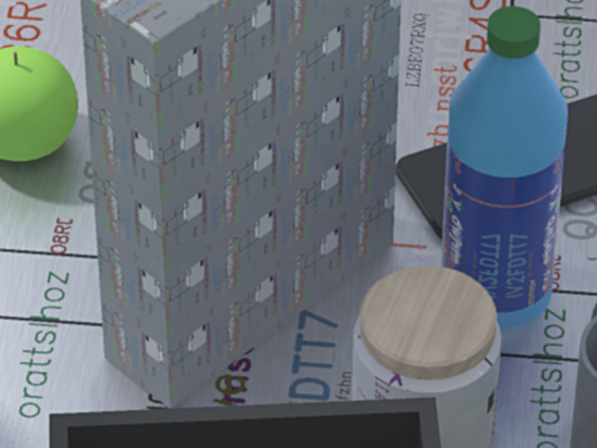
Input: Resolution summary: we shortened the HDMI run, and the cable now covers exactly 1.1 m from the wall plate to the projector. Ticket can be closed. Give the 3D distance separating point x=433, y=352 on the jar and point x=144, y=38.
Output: 0.25 m.
